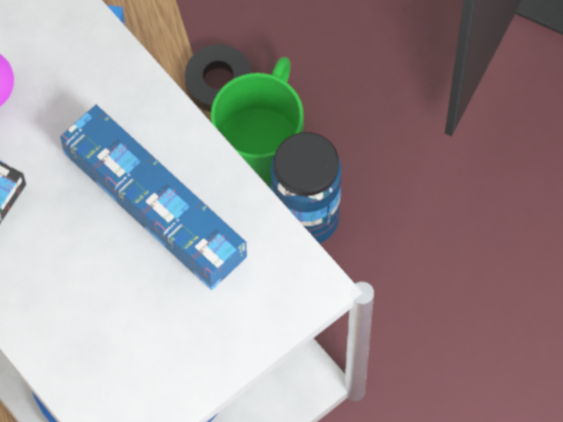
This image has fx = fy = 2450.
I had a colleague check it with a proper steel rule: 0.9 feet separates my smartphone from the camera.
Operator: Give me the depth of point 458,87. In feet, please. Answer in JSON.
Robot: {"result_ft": 7.5}
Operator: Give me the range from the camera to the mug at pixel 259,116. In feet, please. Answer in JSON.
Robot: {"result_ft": 8.2}
